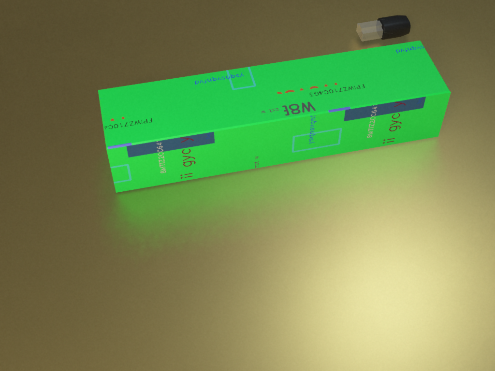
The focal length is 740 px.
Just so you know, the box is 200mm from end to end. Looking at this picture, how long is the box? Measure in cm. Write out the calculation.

True span ≈ 20.0 cm (from the question)
So the length is 20.0 cm.
